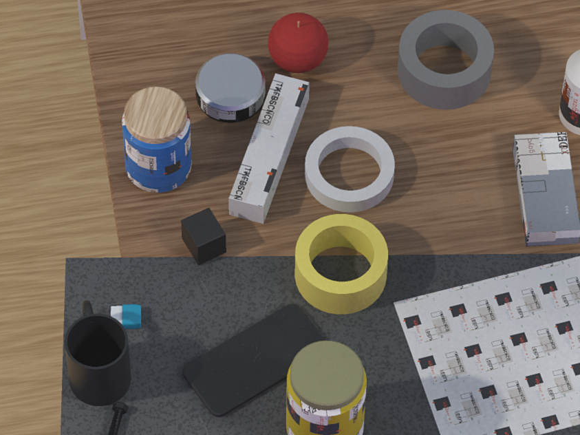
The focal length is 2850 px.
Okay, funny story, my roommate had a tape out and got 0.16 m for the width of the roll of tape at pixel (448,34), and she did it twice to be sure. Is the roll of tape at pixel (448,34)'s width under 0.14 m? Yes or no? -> no
